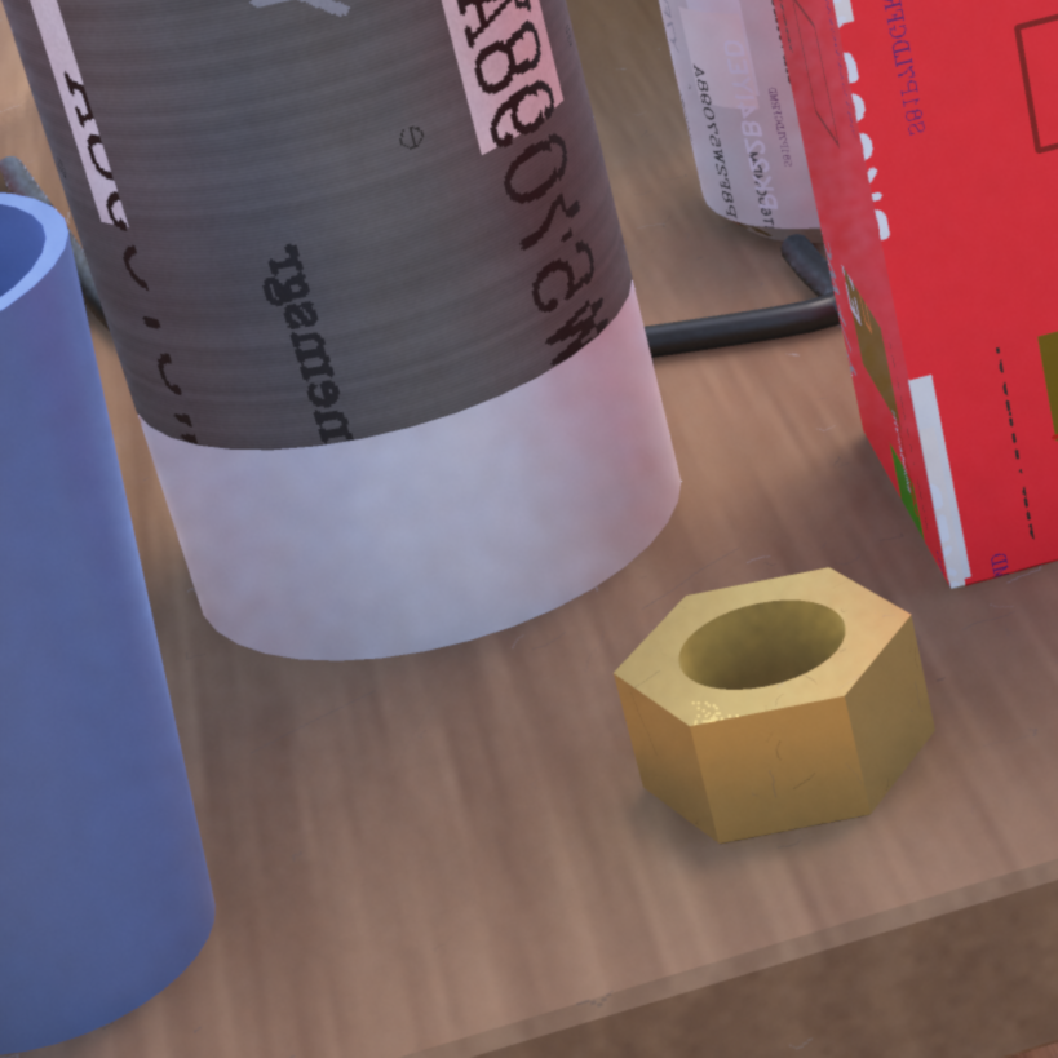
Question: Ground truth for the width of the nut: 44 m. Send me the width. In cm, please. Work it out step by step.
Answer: 44 m can't be right, so I'll go by the picture.
Depth ≈ 45.7 cm
Edges: (629, 734), (922, 676)
Size in the image = √((922 - 629)² + (734 - 676)²) = 299 px
Focal length ≈ 3120 px
Real size = depth · size in the image / focal length = 45.7 · 299 / 3120 = 4.4 cm
